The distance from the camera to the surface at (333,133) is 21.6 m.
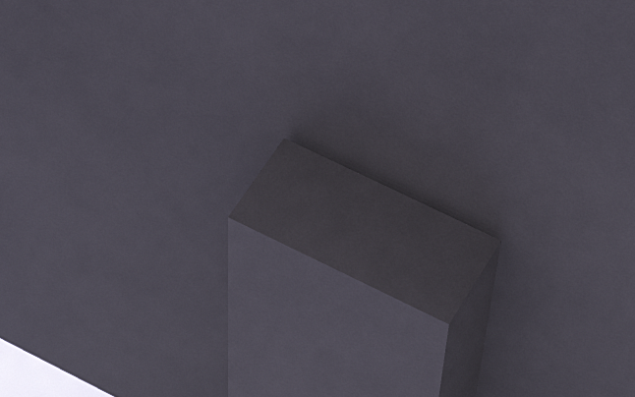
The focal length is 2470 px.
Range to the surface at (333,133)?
It looks closer to 21.6 in, so I'd double-check that 21.6 m.
